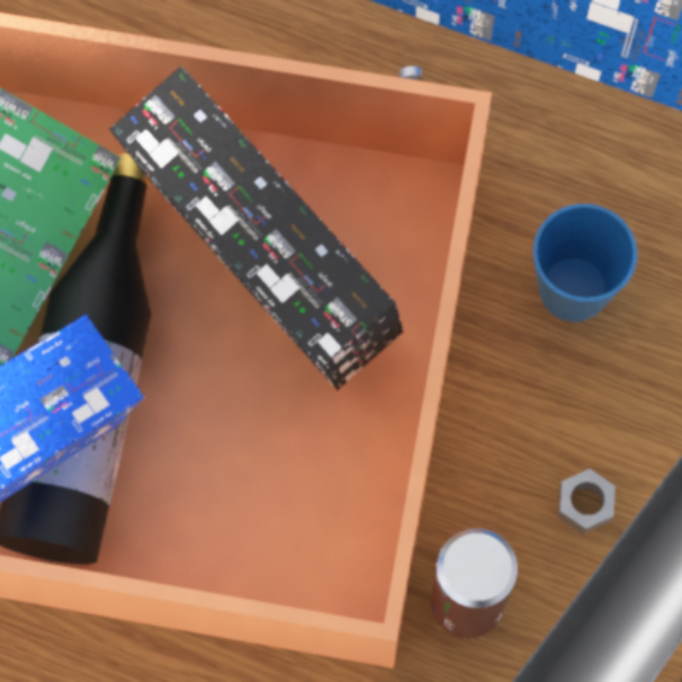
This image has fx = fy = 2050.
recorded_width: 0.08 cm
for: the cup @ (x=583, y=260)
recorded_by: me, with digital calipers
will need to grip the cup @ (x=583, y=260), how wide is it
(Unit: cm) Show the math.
0.08 cm can't be right, so I'll go by the picture.
Distance from the camera ~ 148.5 cm
Endpoints: (541, 296), (620, 217)
Size in the image = sqrt((620 - 541)**2 + (296 - 217)**2) = 112 px
Actual size = distance from the camera * size in the image / focal length = 148.5 * 112 / 2050 = 8.1 cm
